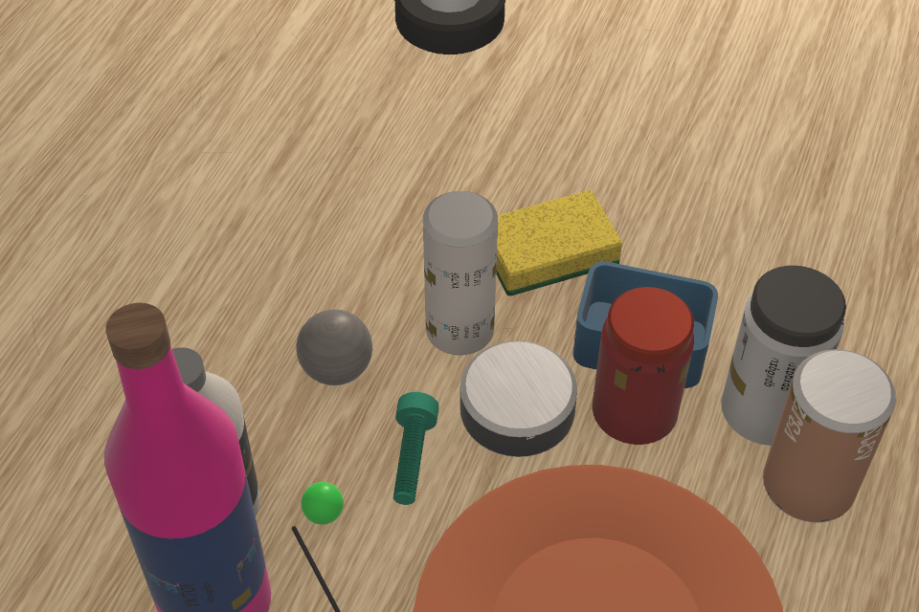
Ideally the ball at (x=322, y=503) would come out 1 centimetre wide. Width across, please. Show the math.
Depth ≈ 96.8 cm
Edge pixels: (301, 503), (343, 503)
Apparent size = 343 - 301 = 42 px
Focal length ≈ 1410 px
Real size = depth * apparent size / focal length = 96.8 * 42 / 1410 = 2.9 cm
